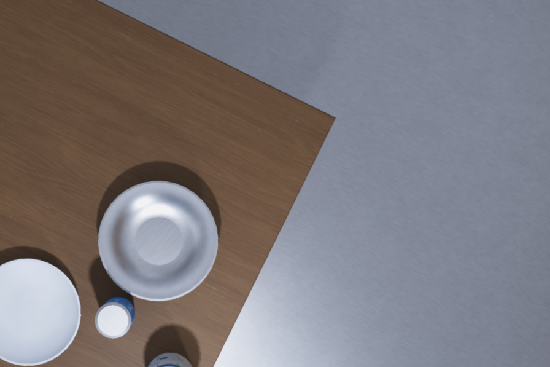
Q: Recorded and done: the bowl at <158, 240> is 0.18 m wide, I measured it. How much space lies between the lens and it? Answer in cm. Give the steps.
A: Real span = 18.0 cm, as given
Edge pixels: (115, 198), (200, 283)
Span in the image = √((200 − 115)² + (283 − 198)²) = 120 px
Focal length ≈ 970 px
Distance from the camera = focal length × real span / span in the image = 970 × 18.0 / 120 = 145.5 cm
